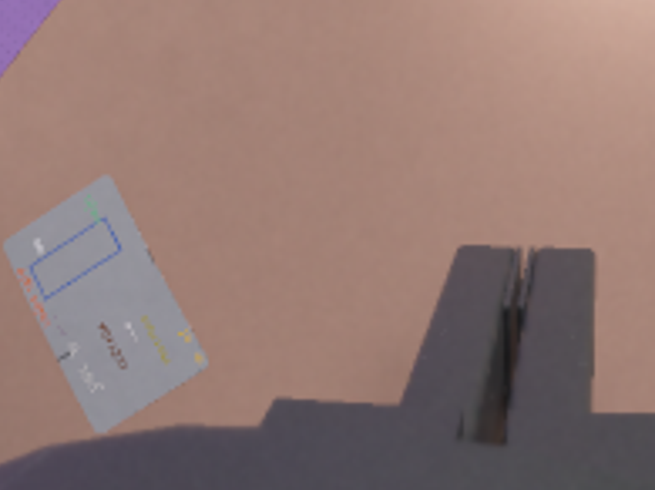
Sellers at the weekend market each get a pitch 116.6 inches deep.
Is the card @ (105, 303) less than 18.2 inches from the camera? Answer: Yes.
